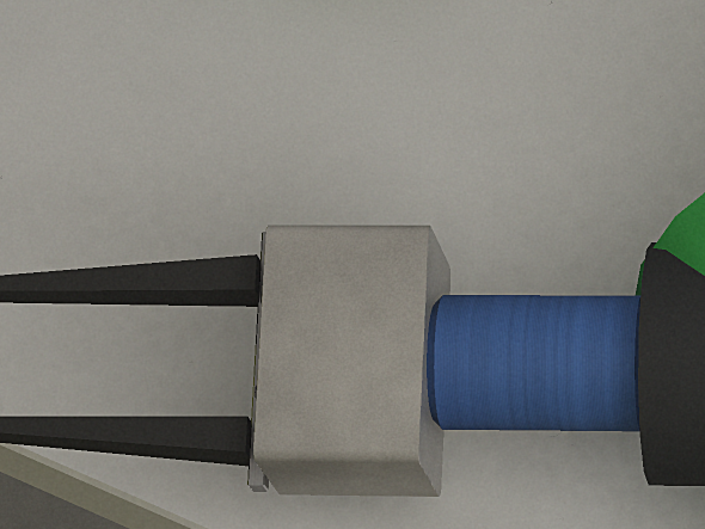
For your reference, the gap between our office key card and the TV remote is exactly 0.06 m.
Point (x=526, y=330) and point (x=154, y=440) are 0.14 m apart.
